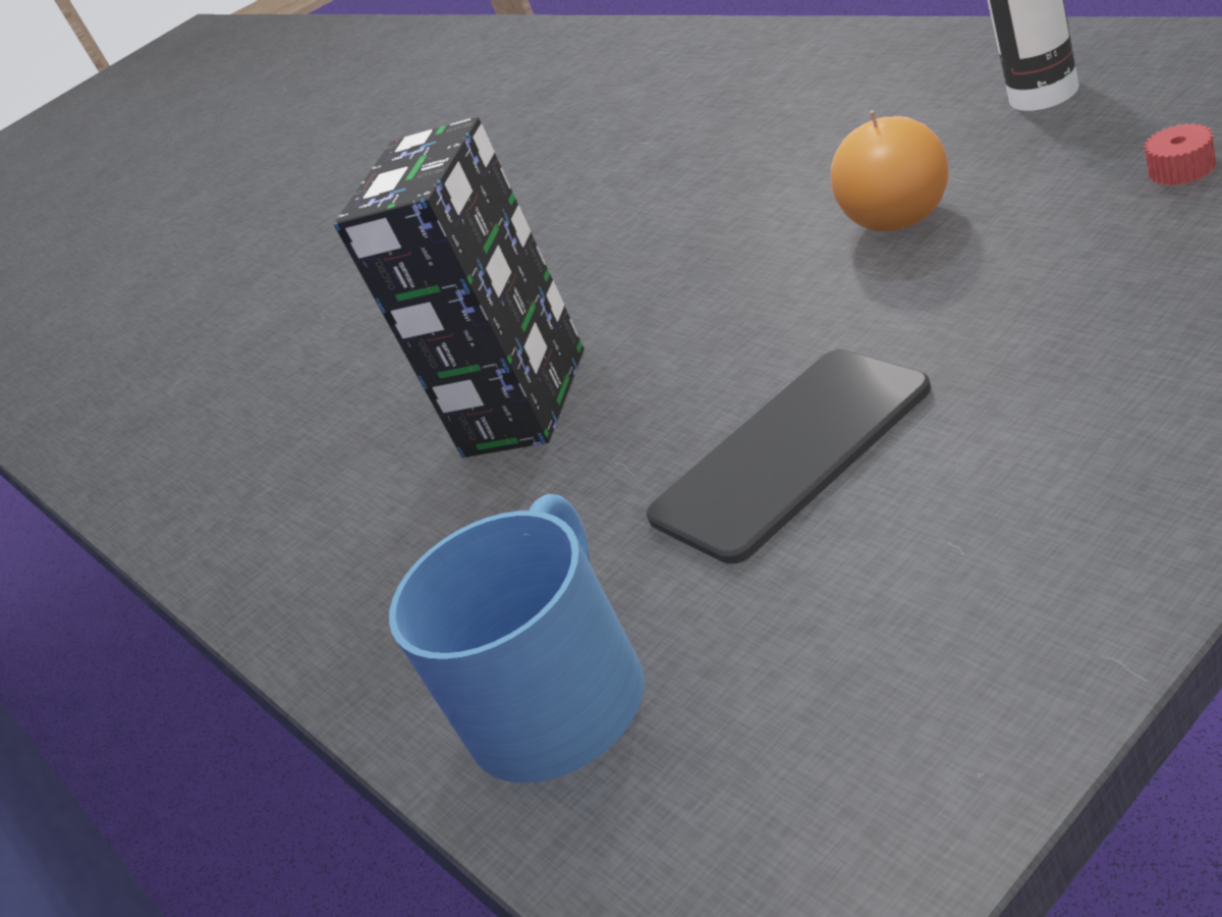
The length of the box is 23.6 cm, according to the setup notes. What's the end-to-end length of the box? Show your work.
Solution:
Physical span ≈ 23.6 cm (your figure)
There's nothing to calculate: the length is 23.6 cm.
